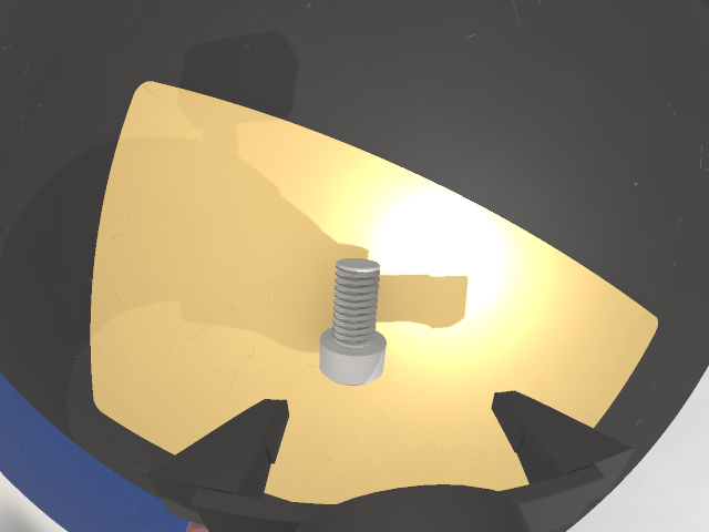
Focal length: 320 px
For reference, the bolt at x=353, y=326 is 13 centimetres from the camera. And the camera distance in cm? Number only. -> 13
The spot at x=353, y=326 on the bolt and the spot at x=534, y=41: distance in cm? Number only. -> 16.7
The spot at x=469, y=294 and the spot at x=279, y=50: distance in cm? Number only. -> 14.8
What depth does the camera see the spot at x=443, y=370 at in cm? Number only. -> 16.1
